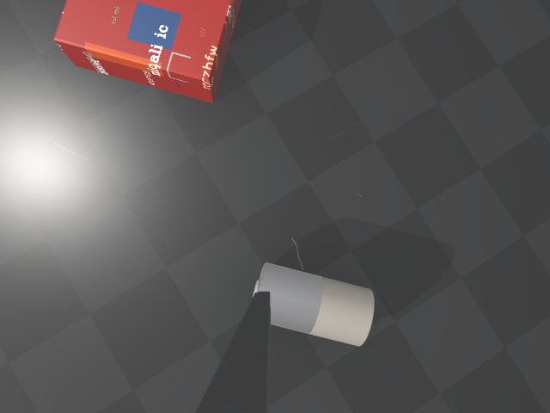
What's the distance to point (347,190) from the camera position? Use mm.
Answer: 220 mm
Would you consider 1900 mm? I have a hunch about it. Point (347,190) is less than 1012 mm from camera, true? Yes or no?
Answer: yes
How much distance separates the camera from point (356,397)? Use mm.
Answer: 209 mm
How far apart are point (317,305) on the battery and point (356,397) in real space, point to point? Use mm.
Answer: 57 mm
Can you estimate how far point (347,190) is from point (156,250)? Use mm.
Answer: 97 mm
